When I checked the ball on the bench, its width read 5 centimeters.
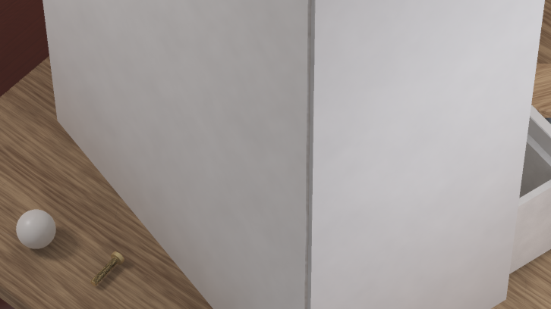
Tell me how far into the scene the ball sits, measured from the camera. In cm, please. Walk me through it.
Actual size = 5.0 cm (as stated)
Endpoints: (22, 215), (49, 242)
Size in pixels = √((49 − 22)² + (242 − 215)²) = 38 px
Focal length ≈ 2380 px
Distance from the camera = focal length × actual size ÷ size in pixels = 2380 × 5.0 ÷ 38 = 313.2 cm
